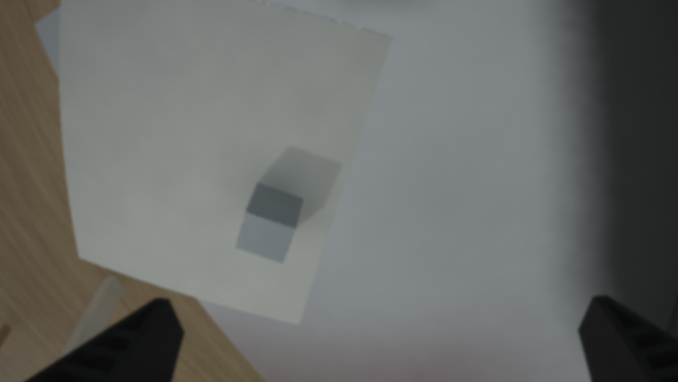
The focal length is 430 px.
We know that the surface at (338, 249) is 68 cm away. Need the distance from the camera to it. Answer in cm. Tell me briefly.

Measured from the camera, the surface at (338, 249) is 68 cm away.

